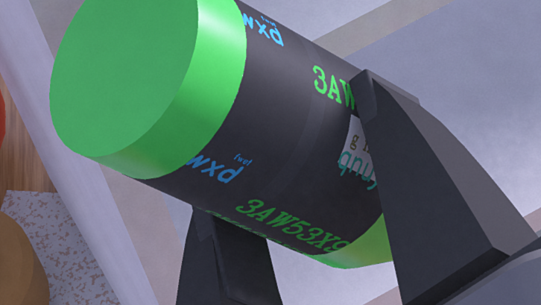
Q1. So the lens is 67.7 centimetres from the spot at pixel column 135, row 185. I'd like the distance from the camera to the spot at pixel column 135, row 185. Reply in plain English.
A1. 67.7 centimetres.

